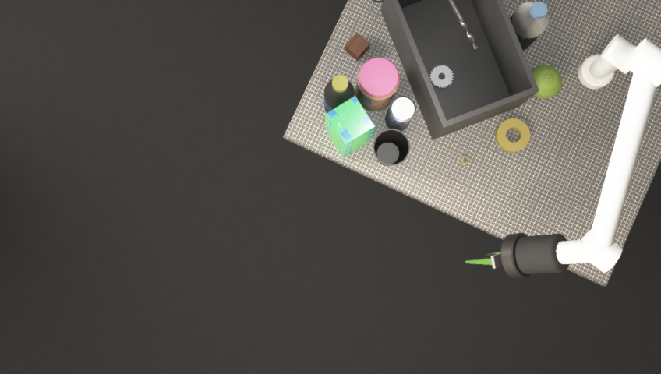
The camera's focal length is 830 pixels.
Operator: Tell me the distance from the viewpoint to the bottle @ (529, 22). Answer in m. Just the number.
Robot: 1.62
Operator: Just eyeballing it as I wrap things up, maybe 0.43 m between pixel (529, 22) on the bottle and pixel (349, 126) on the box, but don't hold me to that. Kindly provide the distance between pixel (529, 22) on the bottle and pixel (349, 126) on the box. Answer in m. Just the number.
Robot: 0.41
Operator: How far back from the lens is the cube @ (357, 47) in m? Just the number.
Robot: 1.74
